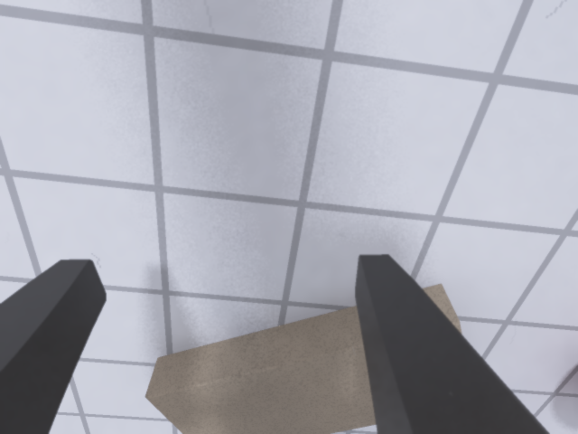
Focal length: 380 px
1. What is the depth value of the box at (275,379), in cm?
16.2 centimetres
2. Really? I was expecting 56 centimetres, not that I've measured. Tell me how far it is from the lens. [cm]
16.2 centimetres
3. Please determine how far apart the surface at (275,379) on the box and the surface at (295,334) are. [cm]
2 centimetres
